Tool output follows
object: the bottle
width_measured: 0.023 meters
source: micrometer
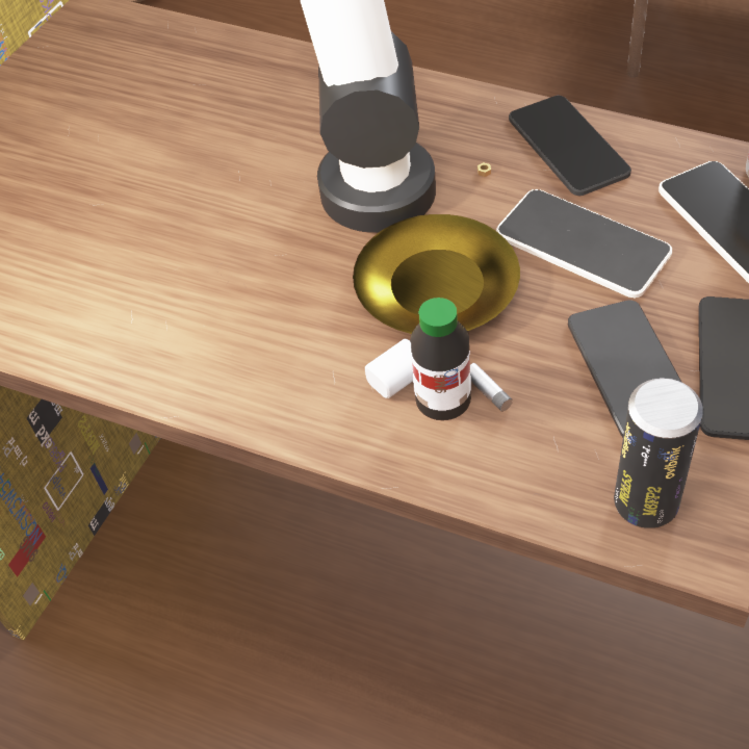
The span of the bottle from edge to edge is 0.023 meters.
